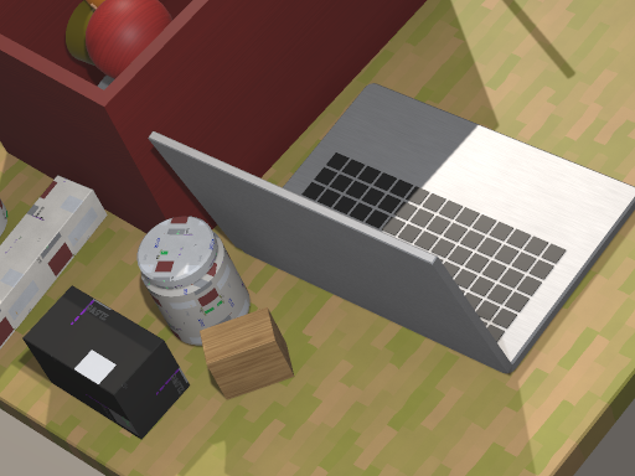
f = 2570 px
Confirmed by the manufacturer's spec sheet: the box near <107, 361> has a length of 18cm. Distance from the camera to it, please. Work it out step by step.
Real size ≈ 18.0 cm, as given
Edges: (40, 318), (172, 402)
Size in the image = √((172 − 40)² + (402 − 318)²) = 156 px
Distance from the camera = focal length × real size ÷ size in the image = 2570 × 18.0 ÷ 156 = 296.5 cm
